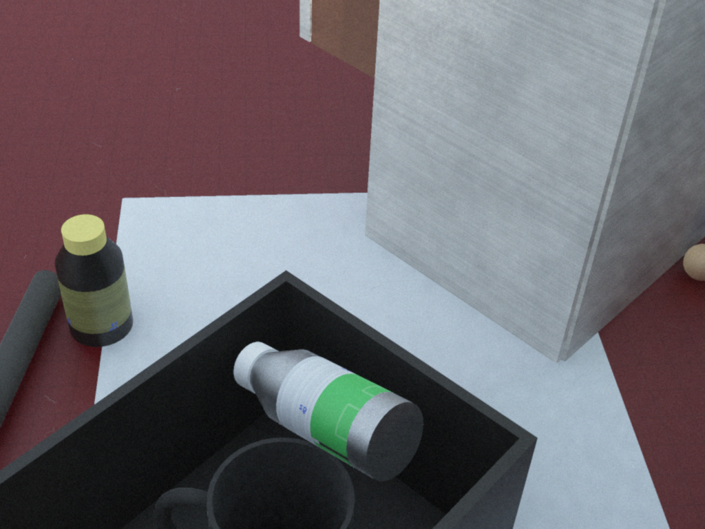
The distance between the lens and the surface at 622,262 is 73.9 cm.
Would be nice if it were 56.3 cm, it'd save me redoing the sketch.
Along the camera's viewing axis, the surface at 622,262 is 73.9 cm out.
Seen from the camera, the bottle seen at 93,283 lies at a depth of 70.9 cm.
